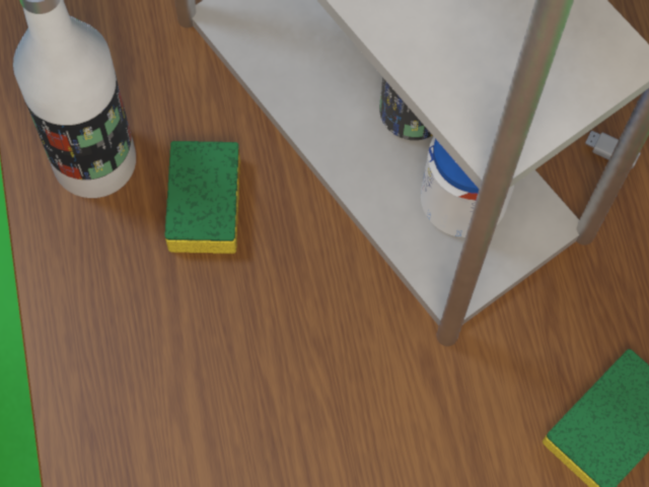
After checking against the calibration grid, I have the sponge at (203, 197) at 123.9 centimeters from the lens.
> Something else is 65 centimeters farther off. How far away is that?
188.9 centimeters
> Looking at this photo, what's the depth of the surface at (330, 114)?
approx. 129.2 centimeters
